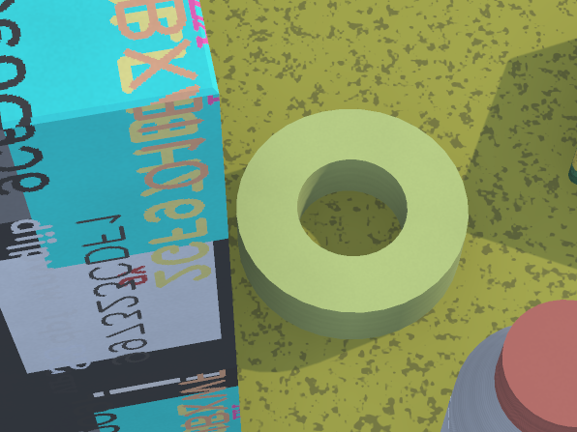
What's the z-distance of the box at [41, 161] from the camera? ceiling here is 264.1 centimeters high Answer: I'd say 22.4 centimeters.
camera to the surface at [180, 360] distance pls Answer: It's 30.3 centimeters away.
